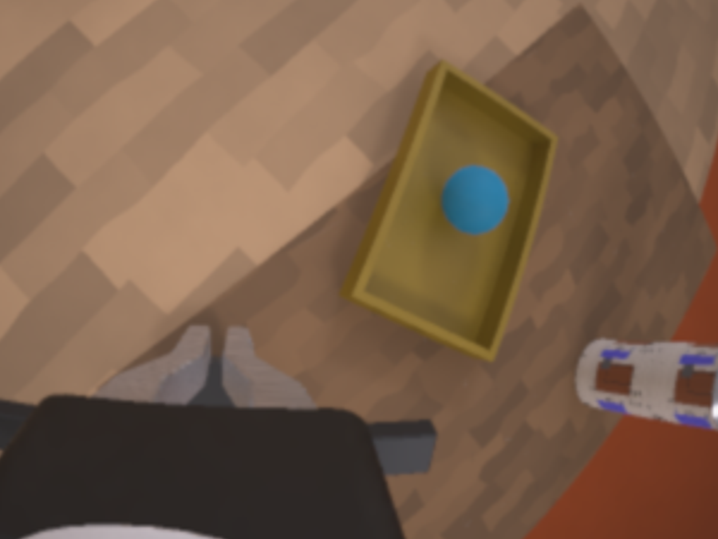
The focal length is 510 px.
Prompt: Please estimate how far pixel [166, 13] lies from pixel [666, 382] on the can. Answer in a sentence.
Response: It comes to 39.9 centimeters.

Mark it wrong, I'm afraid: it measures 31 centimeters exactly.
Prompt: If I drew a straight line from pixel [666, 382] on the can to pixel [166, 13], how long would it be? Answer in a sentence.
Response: The stated value is 31 centimeters.

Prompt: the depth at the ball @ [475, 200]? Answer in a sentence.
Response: That's 22.8 centimeters.

